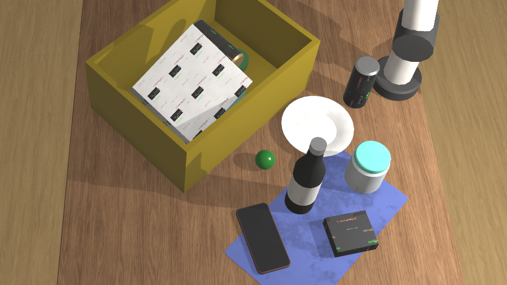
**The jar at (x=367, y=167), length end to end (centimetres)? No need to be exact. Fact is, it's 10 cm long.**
10 cm

